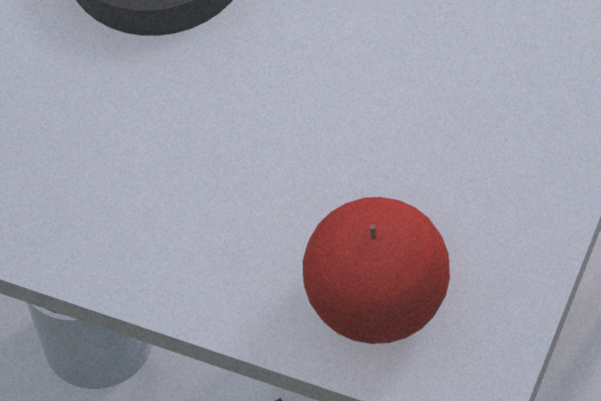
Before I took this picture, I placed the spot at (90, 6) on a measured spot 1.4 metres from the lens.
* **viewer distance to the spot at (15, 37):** 1.41 metres
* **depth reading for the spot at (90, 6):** 1.4 metres
